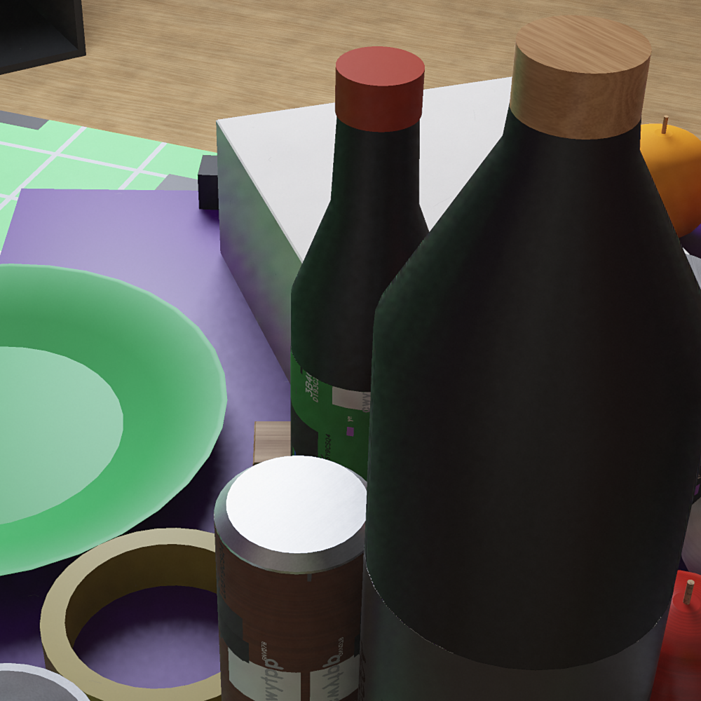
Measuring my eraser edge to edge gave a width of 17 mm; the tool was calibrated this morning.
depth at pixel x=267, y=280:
737 mm.
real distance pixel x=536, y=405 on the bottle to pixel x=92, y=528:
328 mm.
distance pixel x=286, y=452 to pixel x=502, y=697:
266 mm.
